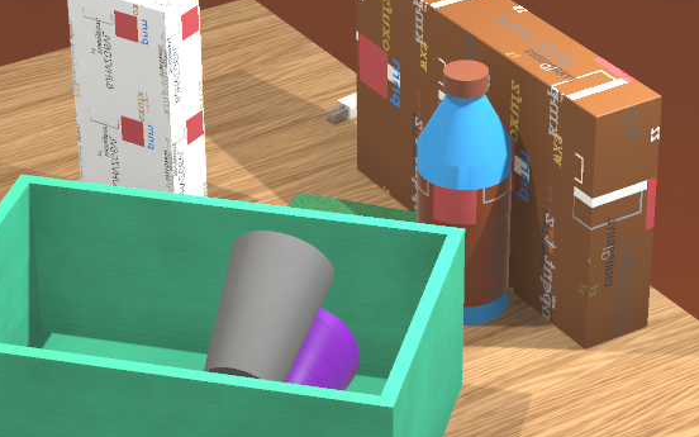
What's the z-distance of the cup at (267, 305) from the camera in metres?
1.47 m
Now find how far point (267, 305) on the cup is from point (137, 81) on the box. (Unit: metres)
0.3 m
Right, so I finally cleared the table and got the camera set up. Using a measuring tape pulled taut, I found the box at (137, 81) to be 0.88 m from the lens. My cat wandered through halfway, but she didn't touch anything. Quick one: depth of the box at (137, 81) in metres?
0.88 m
